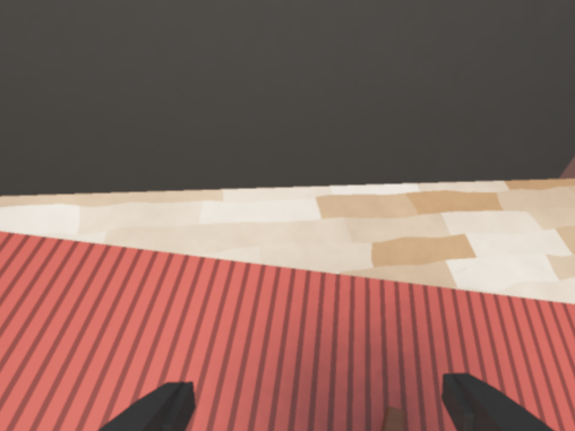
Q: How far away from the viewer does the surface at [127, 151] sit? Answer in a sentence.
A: The z-distance from the camera to the surface at [127, 151] is 66.7 cm.
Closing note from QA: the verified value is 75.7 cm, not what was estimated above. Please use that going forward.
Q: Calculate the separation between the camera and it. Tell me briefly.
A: The depth of the surface at [127, 151] is 75.7 cm.
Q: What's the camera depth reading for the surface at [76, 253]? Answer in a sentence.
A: In camera coordinates, the surface at [76, 253] has a depth of 31.2 cm.
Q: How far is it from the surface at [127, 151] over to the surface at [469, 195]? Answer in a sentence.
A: A straight line from the surface at [127, 151] to the surface at [469, 195] would be 58.3 cm long.
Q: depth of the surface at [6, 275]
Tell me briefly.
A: The depth at the surface at [6, 275] is 29.7 cm.
